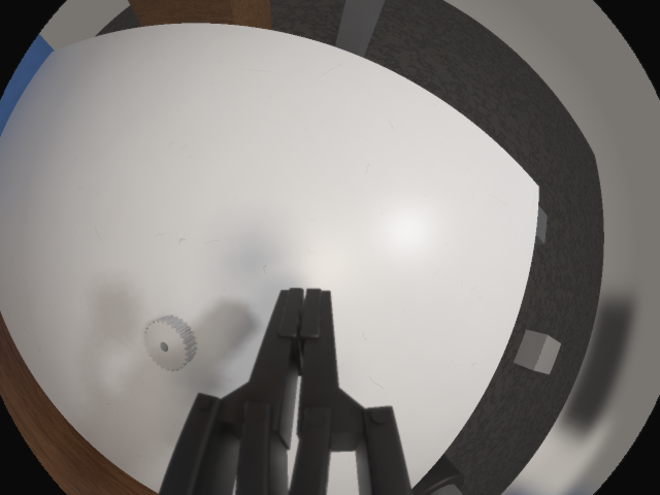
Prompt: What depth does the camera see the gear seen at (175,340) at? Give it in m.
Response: 0.127 metres

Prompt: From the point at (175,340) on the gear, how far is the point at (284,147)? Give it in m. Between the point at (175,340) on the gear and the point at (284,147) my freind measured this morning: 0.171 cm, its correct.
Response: 0.171 cm can't be right. It looks like about 0.171 metres.

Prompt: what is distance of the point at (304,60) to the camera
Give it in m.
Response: 0.177 metres

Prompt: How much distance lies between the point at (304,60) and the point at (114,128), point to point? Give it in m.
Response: 0.226 metres

